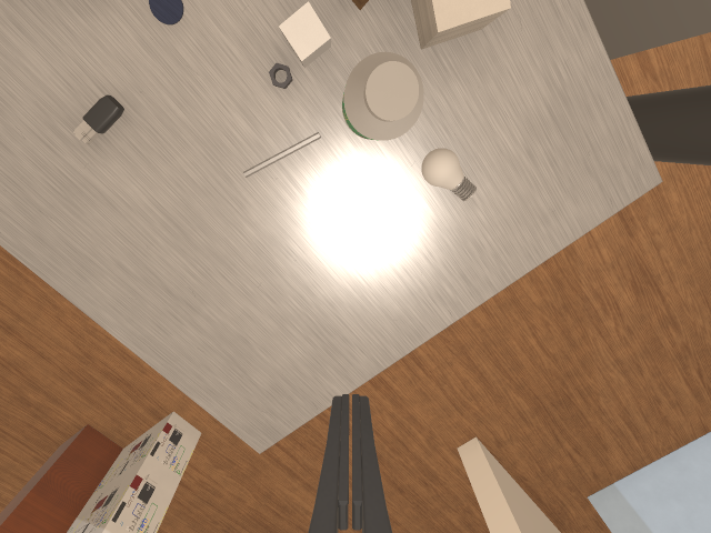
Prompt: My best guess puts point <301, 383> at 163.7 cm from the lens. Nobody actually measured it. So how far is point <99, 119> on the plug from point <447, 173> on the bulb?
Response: 28.4 cm.

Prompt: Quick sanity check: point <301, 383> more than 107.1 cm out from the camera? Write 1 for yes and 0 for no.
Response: 0

